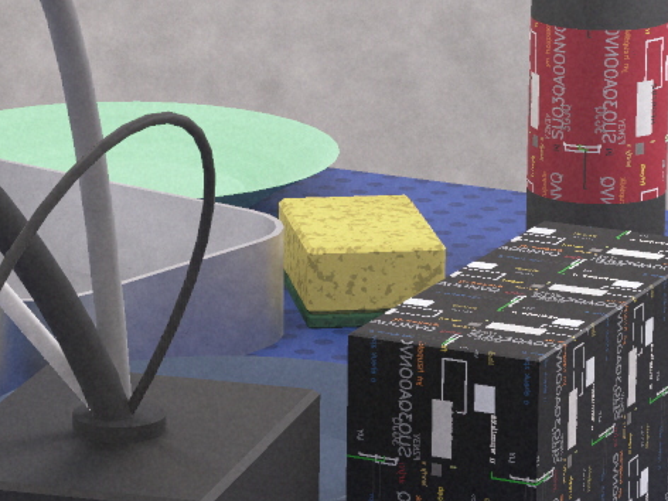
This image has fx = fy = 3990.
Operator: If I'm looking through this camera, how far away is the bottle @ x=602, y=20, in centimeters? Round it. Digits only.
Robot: 168
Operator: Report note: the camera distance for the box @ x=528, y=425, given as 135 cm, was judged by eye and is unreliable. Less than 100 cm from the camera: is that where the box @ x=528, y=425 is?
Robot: no
